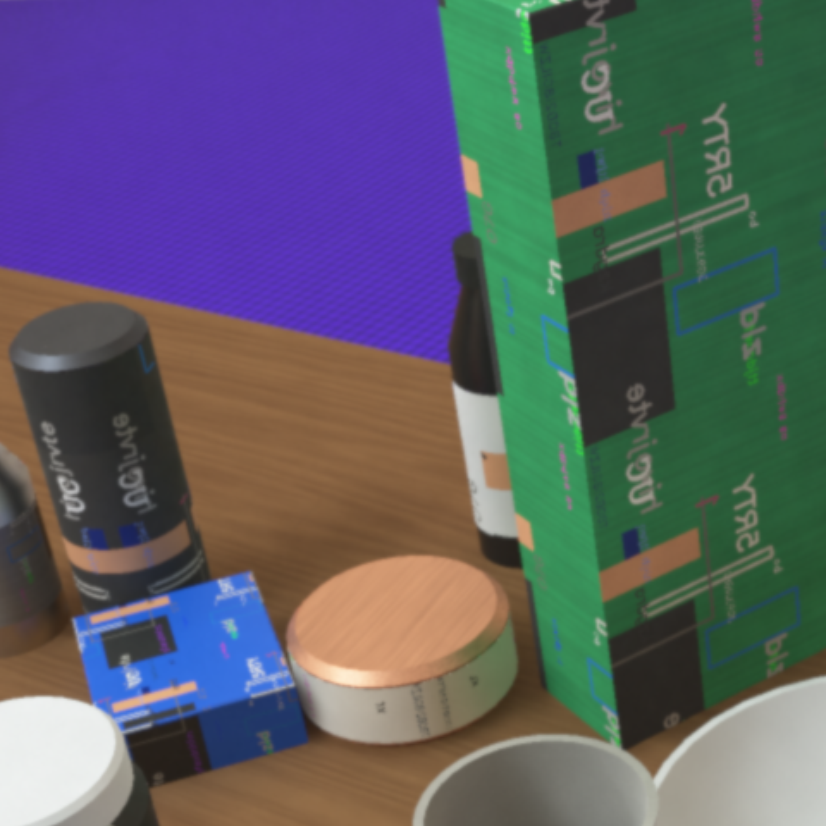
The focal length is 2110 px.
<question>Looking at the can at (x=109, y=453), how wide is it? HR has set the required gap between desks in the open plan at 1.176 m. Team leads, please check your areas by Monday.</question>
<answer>0.051 m.</answer>
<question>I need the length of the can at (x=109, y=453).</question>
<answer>0.118 m.</answer>
